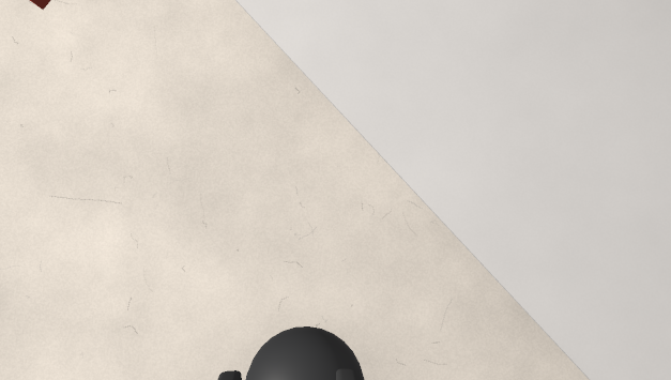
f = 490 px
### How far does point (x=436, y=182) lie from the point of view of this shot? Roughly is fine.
0.19 meters

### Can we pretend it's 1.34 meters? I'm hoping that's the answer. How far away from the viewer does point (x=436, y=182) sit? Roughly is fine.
0.19 meters

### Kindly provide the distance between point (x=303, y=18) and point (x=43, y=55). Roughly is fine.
0.1 meters

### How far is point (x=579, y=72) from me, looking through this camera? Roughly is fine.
0.2 meters

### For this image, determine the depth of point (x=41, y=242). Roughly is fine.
0.18 meters

